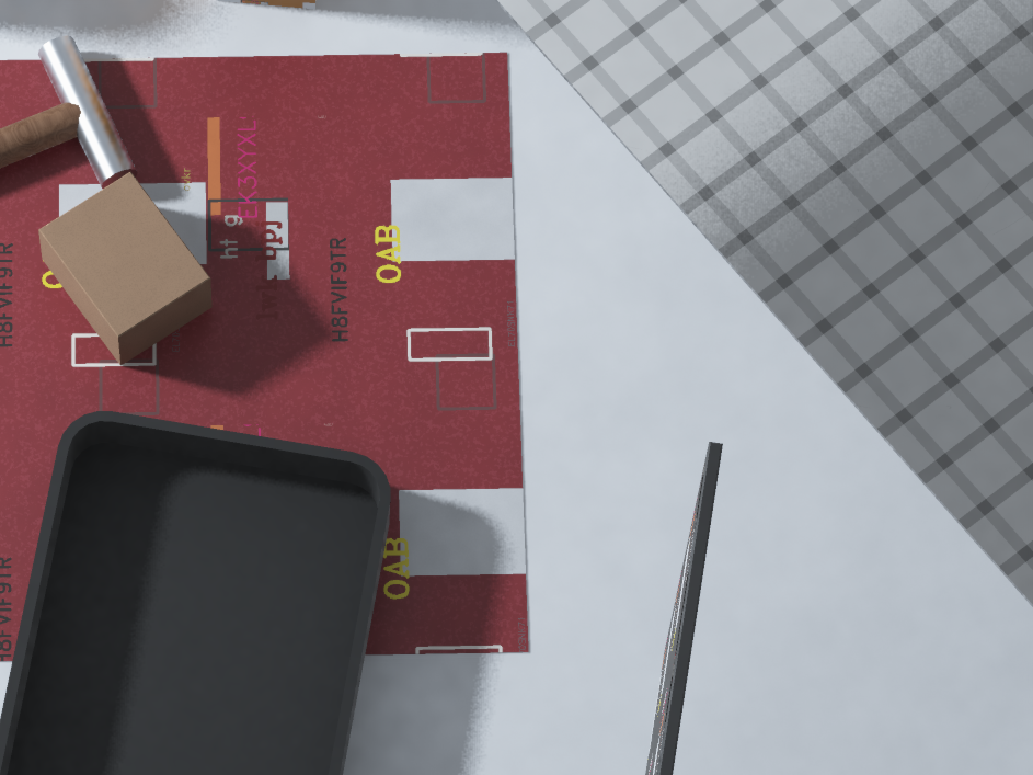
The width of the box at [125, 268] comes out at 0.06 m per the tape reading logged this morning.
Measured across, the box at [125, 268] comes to 0.06 m.
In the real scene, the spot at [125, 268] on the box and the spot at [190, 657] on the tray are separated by 0.19 m, point to point.
